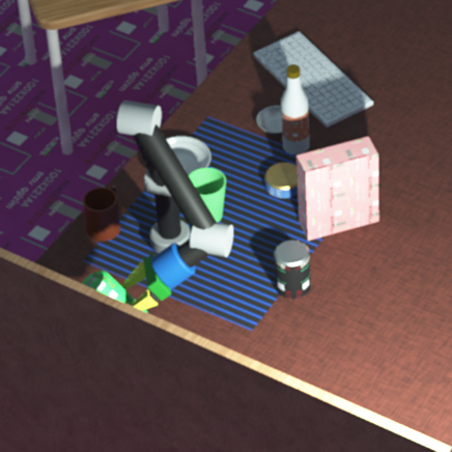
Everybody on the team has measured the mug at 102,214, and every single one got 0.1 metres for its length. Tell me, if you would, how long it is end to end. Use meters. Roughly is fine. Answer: 0.1 metres
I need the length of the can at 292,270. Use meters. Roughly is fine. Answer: 0.1 metres
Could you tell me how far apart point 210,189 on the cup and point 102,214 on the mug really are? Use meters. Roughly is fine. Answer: 0.2 metres
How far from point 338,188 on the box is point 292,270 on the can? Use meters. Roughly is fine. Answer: 0.2 metres
